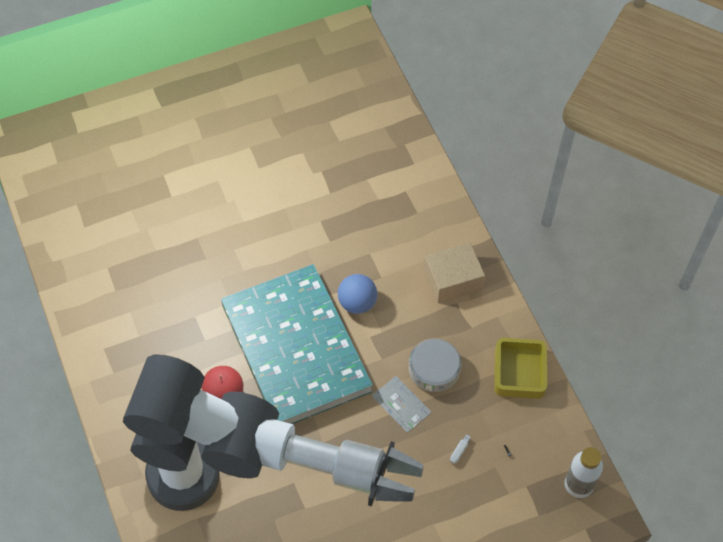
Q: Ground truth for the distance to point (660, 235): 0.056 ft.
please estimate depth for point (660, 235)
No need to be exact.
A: About 11 ft, going by the photo. Is 0.056 ft a typo?
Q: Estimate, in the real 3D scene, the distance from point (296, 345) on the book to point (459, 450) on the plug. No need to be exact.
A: 1 ft
